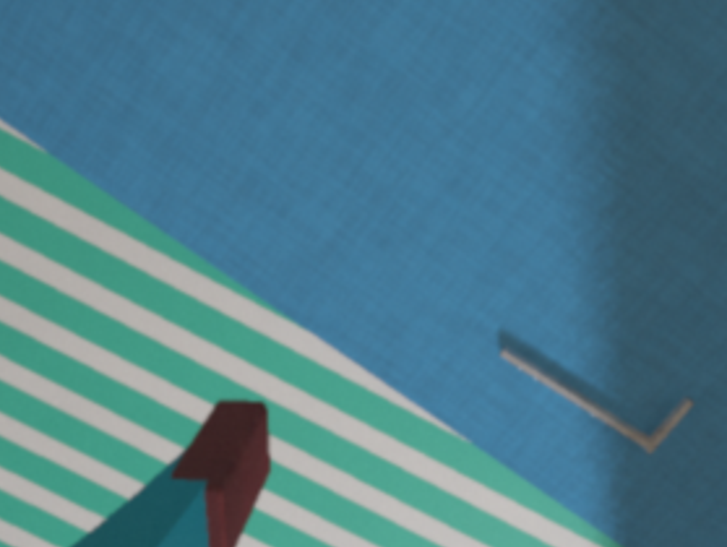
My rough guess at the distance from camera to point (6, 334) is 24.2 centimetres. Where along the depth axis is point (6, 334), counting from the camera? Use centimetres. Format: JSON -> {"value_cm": 25.6}
